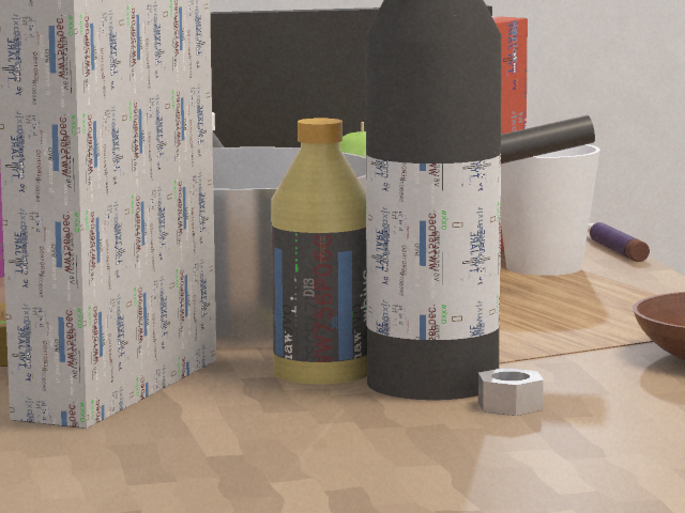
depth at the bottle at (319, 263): 4.9 feet
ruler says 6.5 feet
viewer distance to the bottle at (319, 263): 6.5 feet
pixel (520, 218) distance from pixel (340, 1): 13 feet
